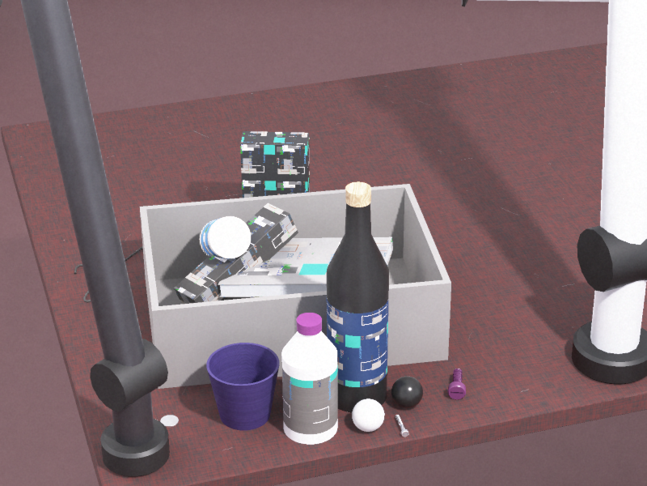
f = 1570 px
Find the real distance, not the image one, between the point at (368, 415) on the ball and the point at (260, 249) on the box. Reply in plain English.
The distance is about 0.31 meters.
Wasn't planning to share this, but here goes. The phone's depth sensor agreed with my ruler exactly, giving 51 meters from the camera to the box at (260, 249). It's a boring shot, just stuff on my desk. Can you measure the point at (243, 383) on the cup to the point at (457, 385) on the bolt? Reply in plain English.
About 0.27 meters, straight-line.
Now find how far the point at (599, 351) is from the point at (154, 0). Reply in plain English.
~3.53 meters
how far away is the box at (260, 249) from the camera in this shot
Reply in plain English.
I think there's been a mix-up: it looks like 2.09 meters, not 51 meters.
